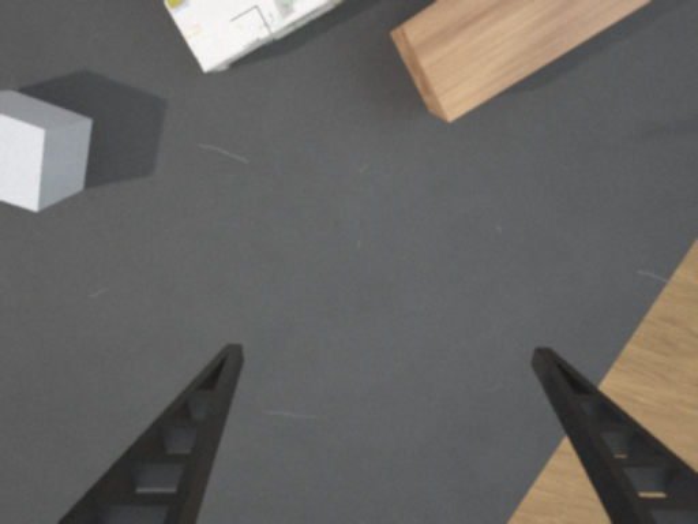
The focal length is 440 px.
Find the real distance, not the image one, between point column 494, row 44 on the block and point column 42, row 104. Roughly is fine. Straight line: 8 in.
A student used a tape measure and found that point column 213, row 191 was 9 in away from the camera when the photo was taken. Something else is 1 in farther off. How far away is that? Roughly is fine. That would be 10 in.
